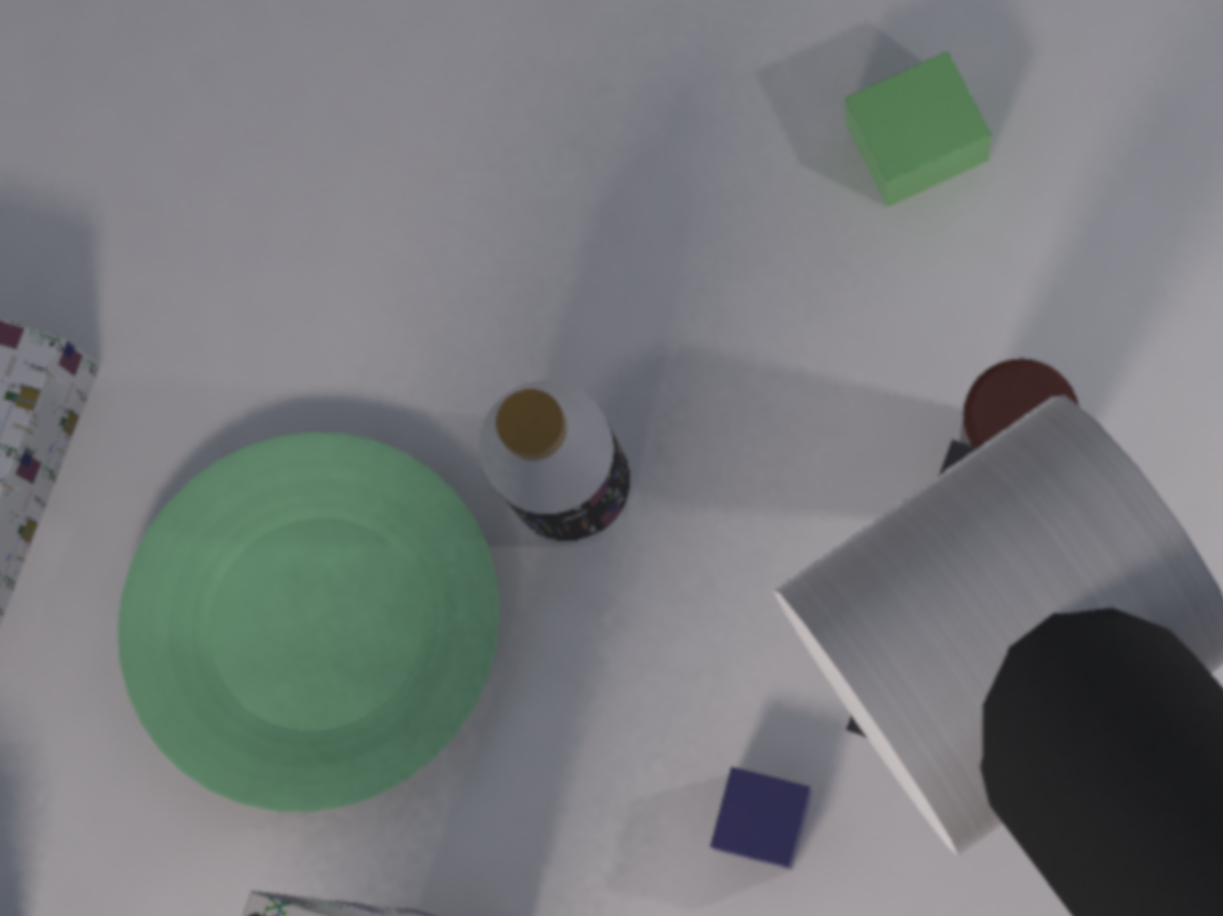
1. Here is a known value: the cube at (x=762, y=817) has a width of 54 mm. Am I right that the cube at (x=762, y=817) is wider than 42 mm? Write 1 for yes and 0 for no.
1
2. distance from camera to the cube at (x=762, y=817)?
1535 mm
